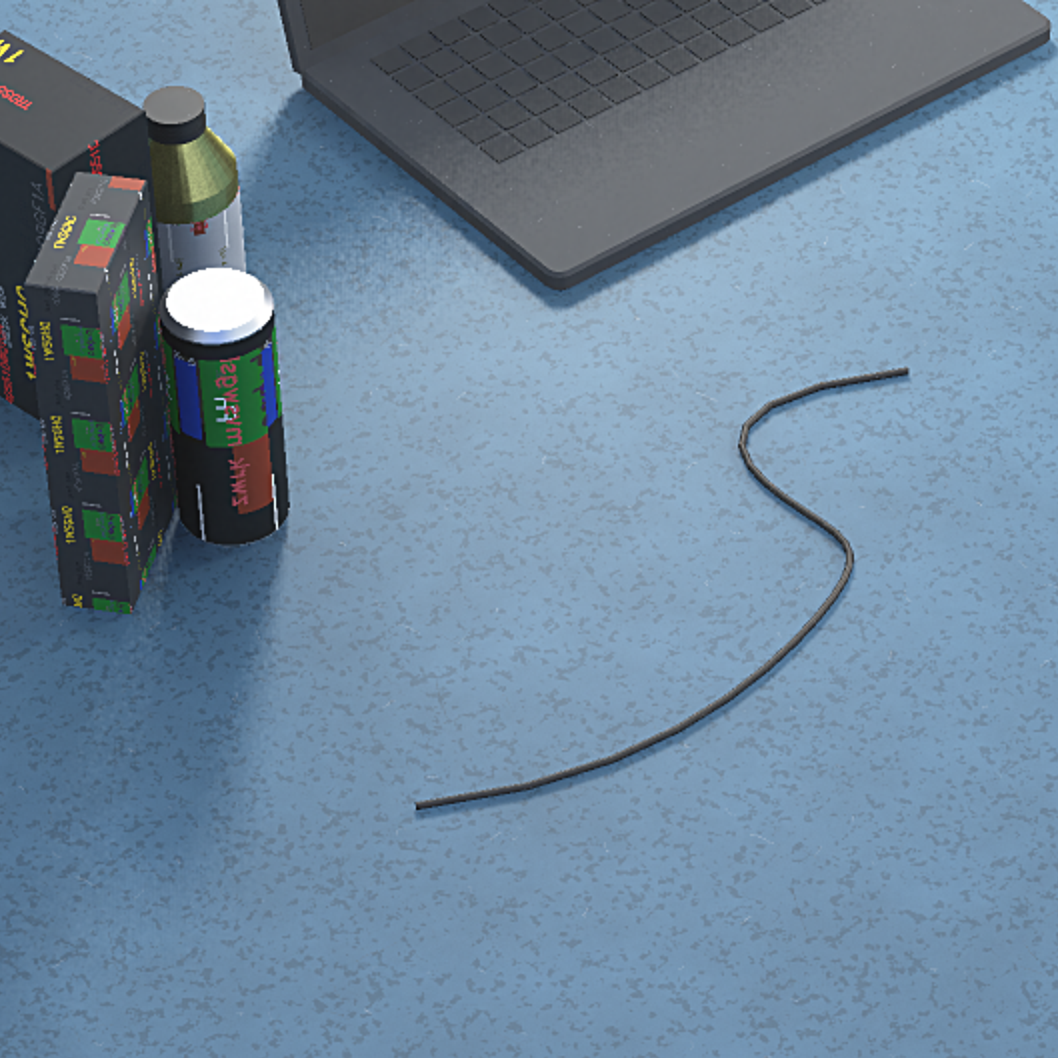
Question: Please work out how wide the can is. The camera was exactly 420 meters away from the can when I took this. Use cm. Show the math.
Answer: 420 meters can't be right, so I'll go by the picture.
Distance from the camera ≈ 255.2 cm
Edges: (171, 413), (280, 402)
Apparent size = √((280 − 171)² + (413 − 402)²) = 110 px
Focal length ≈ 5490 px
True size = distance from the camera × apparent size ÷ focal length = 255.2 × 110 ÷ 5490 = 5.1 cm
